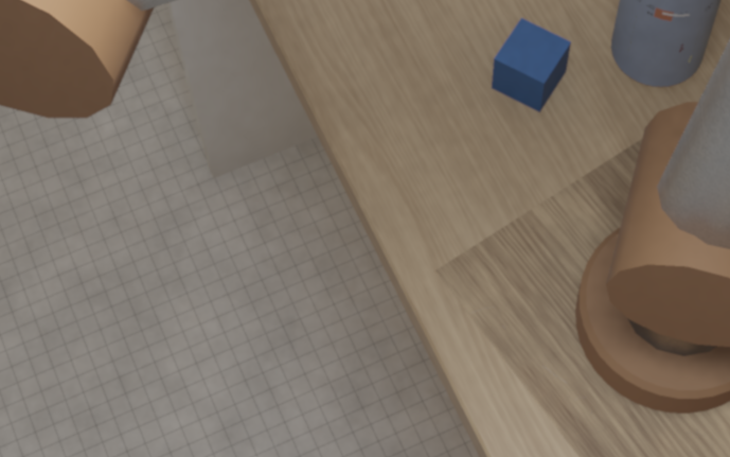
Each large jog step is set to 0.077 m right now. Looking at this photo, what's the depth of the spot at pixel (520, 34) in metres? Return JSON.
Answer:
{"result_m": 1.047}
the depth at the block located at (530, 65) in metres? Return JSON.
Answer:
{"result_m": 1.036}
